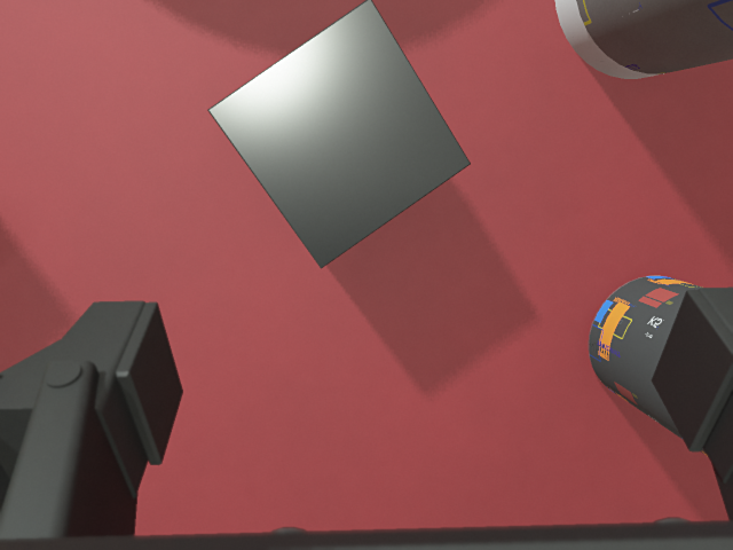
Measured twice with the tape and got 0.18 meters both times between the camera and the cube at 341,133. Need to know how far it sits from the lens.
0.18 meters
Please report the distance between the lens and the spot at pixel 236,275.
~0.241 meters
